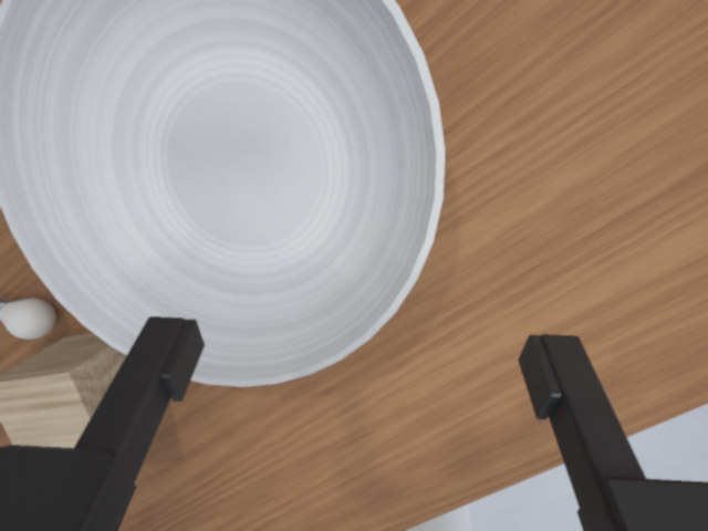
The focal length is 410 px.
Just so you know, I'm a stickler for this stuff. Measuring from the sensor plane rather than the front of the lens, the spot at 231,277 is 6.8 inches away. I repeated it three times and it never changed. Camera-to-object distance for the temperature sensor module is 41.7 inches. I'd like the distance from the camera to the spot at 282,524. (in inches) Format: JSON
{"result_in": 8.6}
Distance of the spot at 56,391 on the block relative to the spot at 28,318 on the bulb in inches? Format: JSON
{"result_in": 1.8}
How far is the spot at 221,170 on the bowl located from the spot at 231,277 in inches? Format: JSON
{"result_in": 1.7}
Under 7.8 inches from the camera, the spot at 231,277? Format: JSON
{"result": true}
